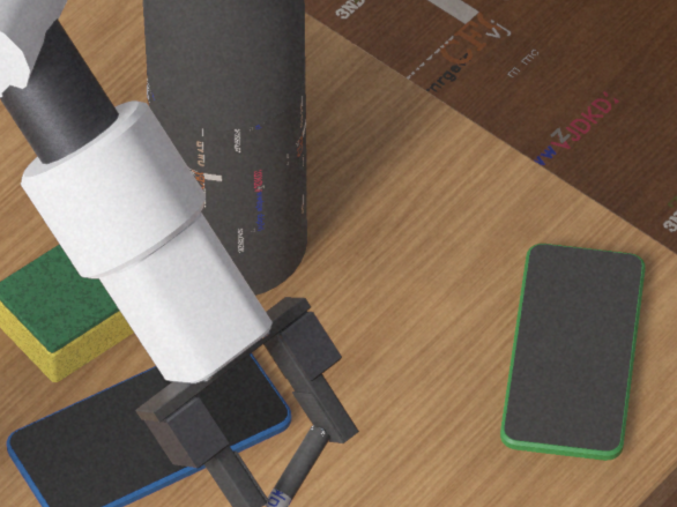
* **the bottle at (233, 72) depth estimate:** 2.11 metres
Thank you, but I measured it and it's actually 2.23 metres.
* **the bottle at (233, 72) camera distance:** 2.23 metres
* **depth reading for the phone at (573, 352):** 2.37 metres
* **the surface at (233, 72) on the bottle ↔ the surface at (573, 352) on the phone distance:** 0.29 metres
